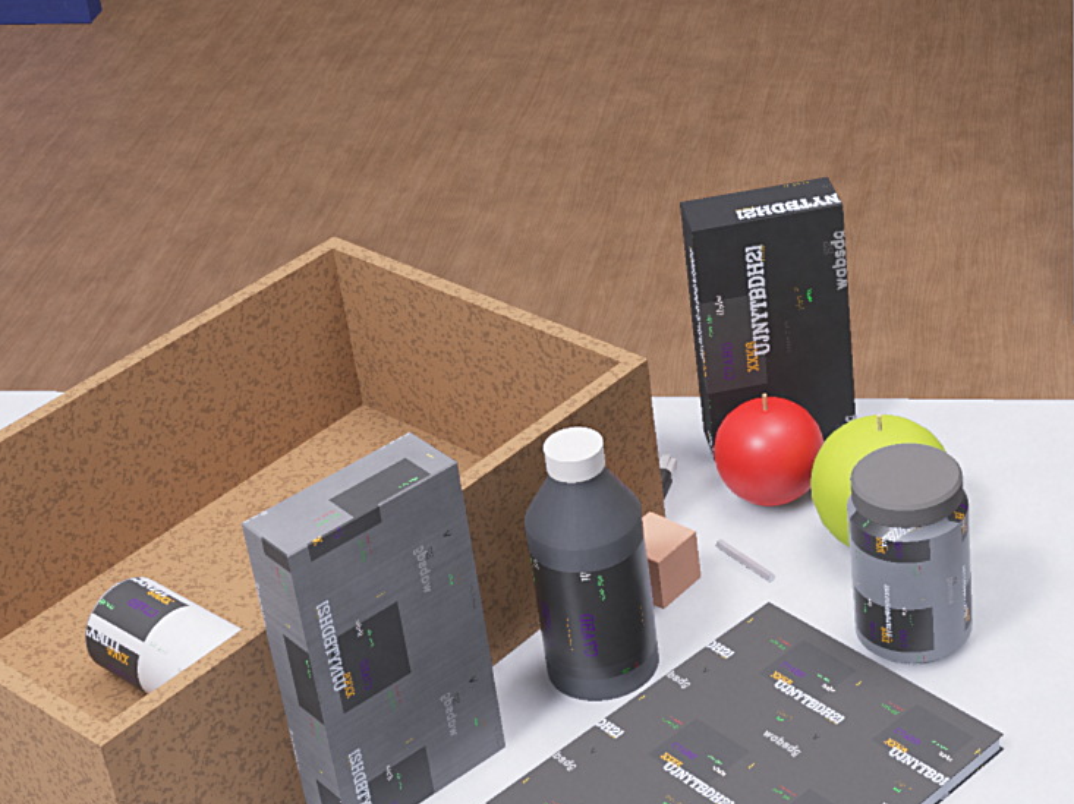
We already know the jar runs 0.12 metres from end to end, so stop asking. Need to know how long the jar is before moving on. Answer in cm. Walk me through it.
Real span = 12.0 cm (given)
There's nothing to calculate: the length is 12.0 cm.
